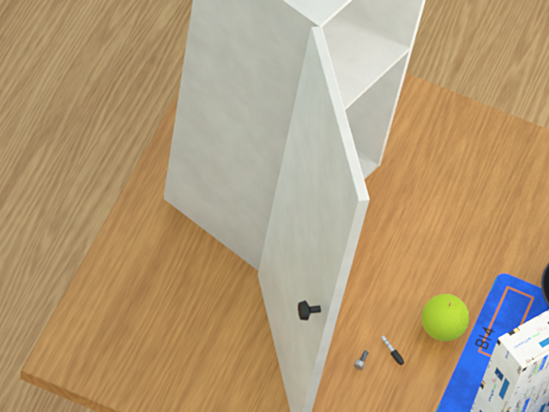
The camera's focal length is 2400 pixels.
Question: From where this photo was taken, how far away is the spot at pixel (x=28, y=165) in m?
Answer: 4.58

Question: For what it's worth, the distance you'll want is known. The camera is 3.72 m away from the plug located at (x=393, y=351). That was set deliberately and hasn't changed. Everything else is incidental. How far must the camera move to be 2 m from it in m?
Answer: 1.72

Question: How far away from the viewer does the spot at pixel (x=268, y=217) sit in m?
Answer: 3.67

